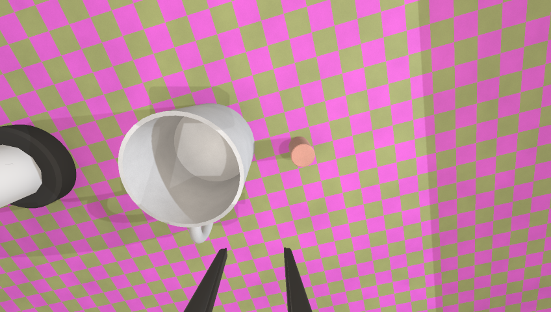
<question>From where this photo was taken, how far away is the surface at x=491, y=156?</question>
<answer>Around 23.5 centimeters.</answer>
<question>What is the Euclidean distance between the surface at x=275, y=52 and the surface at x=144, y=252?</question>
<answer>Around 28.7 centimeters.</answer>
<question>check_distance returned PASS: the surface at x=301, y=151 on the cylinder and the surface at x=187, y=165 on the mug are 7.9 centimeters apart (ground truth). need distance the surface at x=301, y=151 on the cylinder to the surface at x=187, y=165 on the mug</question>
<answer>7.9 centimeters.</answer>
